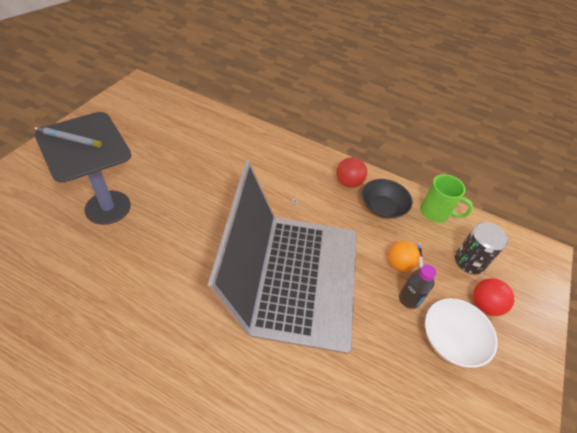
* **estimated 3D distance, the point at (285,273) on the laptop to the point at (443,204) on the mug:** 16.5 in
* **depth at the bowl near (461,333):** 33 in
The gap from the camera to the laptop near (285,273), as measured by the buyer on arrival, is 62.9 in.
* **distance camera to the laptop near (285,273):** 62.9 in
